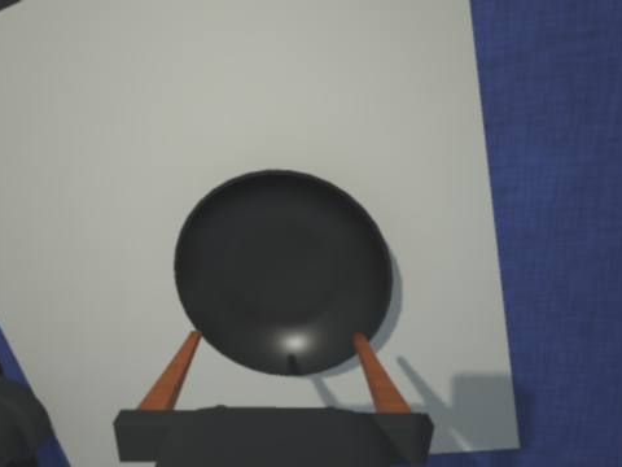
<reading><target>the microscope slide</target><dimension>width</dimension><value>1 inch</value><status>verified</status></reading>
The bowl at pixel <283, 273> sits 9.8 inches from the camera.
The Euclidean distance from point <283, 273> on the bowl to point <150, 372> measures 6.8 inches.
